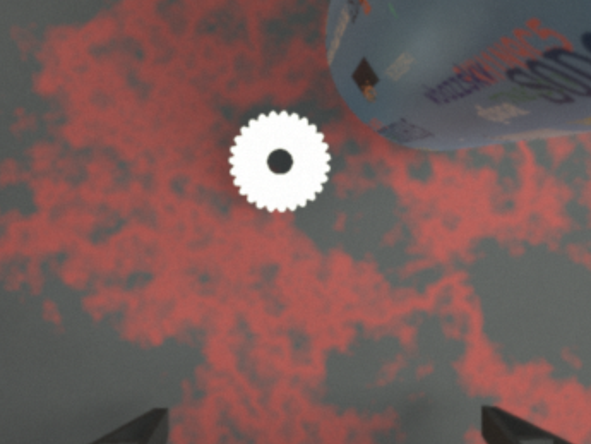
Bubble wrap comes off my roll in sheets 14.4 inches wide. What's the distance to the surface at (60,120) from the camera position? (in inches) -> 6.3
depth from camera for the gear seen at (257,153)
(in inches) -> 5.7
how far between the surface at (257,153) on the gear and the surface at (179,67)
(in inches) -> 1.3
